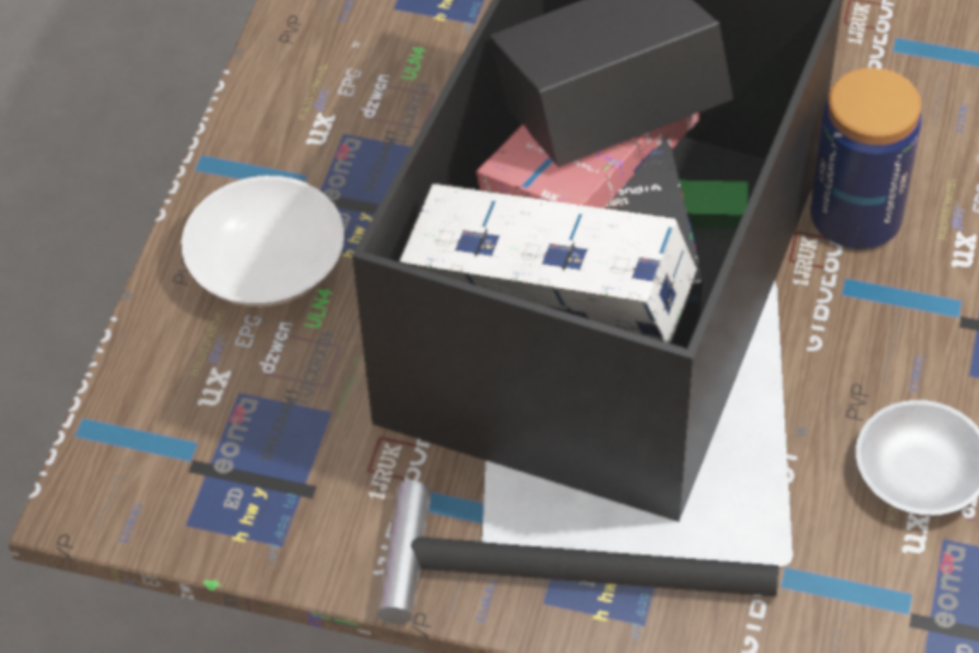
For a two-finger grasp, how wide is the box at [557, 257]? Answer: 0.08 meters
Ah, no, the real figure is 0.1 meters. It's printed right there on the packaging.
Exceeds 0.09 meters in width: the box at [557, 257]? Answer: yes
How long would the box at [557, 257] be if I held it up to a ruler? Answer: 0.27 meters
